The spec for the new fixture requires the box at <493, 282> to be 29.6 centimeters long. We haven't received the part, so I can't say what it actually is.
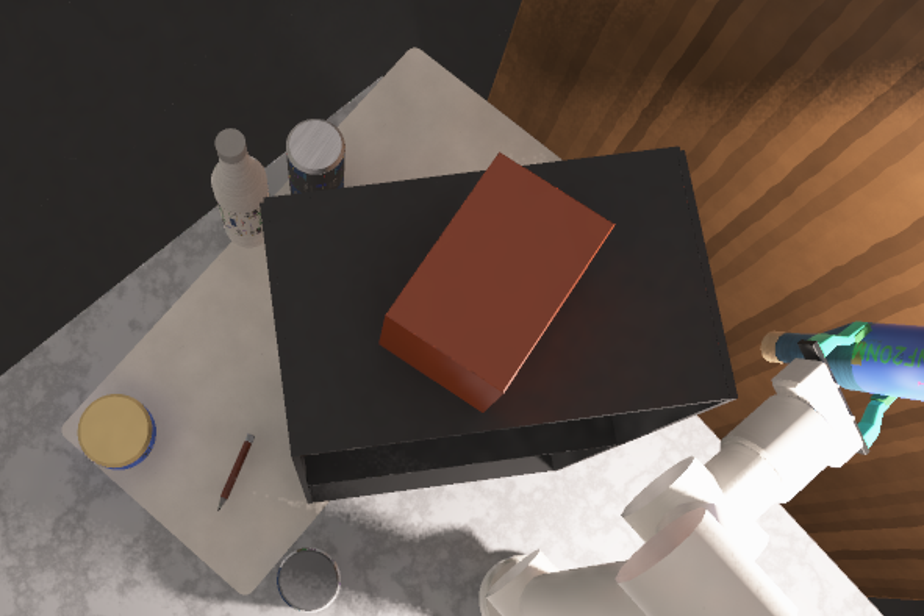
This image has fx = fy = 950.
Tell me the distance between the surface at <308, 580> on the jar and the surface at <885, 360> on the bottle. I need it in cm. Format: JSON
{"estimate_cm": 56.3}
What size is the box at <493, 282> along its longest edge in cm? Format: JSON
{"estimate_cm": 13.5}
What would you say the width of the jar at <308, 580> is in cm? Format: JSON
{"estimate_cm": 6.4}
